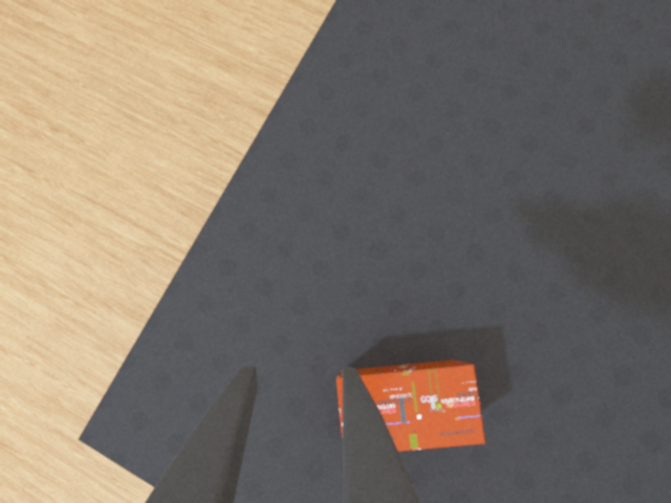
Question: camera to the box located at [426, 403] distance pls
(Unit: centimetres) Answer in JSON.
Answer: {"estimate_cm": 32.4}

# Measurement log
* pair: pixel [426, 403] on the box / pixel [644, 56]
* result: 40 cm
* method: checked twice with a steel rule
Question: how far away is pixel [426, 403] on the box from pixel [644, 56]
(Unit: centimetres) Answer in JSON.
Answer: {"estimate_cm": 40}

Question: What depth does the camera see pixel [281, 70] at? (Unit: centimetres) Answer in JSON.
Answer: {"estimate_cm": 142.2}

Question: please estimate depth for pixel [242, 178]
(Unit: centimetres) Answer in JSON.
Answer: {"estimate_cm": 47.1}

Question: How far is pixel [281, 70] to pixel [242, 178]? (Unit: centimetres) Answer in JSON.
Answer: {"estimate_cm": 105.9}

